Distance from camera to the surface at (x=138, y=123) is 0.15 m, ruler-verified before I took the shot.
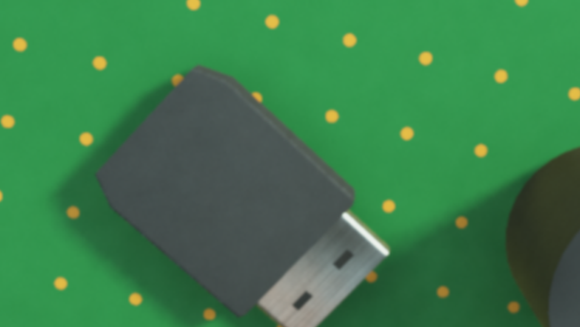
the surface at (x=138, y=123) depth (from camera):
0.15 m
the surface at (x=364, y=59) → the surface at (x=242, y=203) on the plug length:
0.03 m
